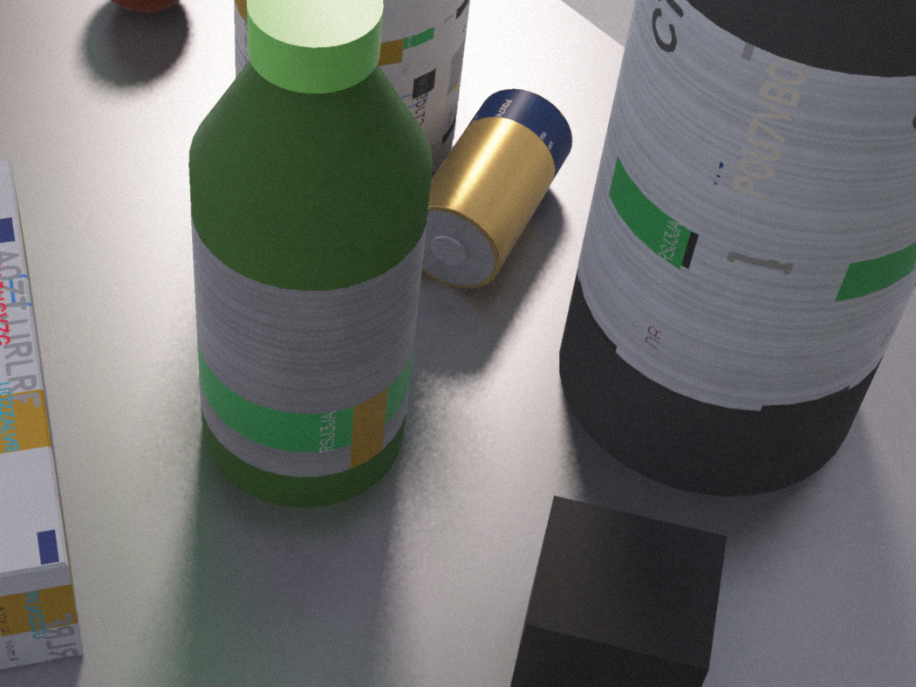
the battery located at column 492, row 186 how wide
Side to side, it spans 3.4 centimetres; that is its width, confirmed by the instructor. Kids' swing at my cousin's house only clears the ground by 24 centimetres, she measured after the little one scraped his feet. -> 3.4 centimetres
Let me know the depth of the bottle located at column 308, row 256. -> 40.1 centimetres
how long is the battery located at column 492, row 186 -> 7.3 centimetres
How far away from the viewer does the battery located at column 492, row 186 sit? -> 52.6 centimetres
